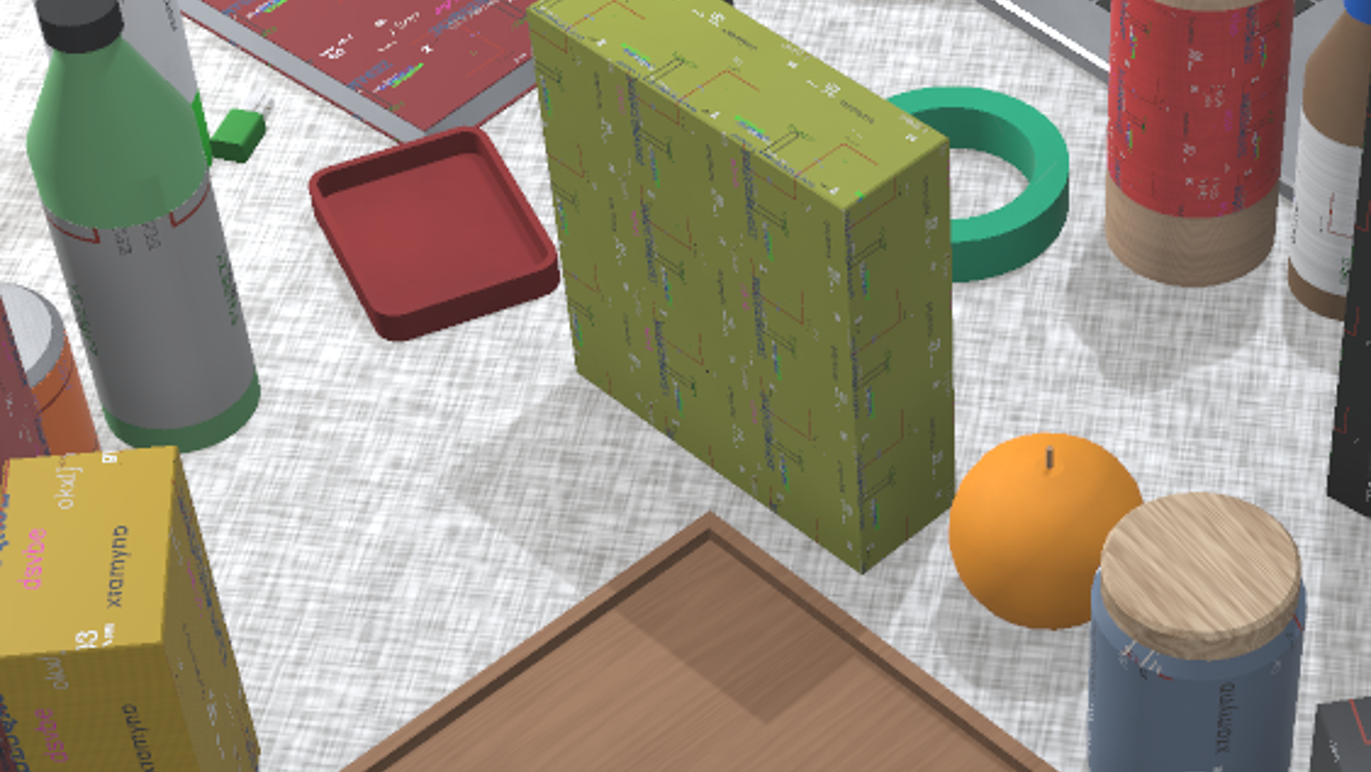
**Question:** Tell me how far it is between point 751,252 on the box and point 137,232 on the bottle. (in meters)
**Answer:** Around 0.246 m.

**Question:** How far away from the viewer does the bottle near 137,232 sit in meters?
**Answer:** Roughly 1.251 m.

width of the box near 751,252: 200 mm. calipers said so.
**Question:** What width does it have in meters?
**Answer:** 0.2 m

